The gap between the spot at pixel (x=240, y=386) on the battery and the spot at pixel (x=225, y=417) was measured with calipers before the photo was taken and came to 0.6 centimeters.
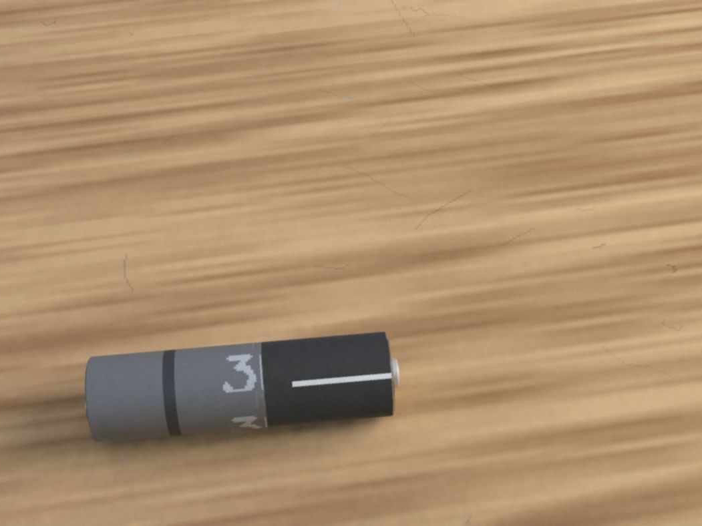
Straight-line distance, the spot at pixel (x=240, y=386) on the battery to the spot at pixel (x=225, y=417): 0.6 centimeters.
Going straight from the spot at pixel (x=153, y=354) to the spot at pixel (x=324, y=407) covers 3 centimeters.
